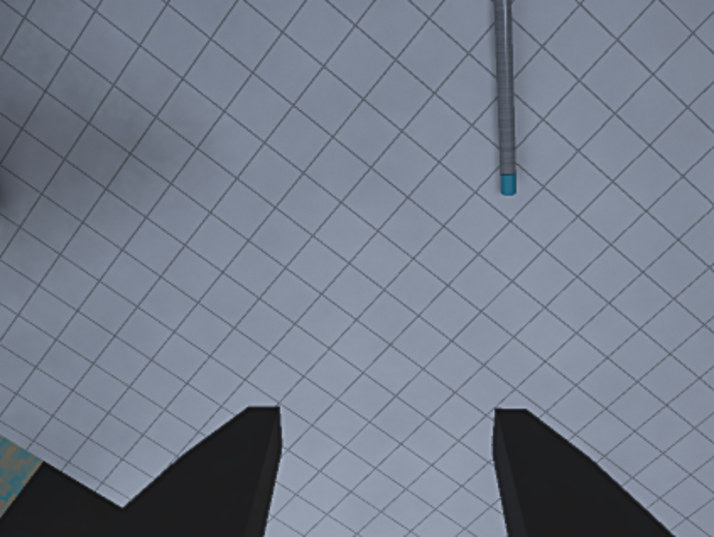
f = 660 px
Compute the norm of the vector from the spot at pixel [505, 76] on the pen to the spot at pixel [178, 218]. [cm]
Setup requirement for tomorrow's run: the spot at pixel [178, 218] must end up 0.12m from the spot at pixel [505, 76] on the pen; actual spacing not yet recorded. I'd say 21.8 cm.
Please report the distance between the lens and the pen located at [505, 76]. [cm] About 35.8 cm.
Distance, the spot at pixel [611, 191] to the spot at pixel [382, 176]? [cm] Around 13.9 cm.
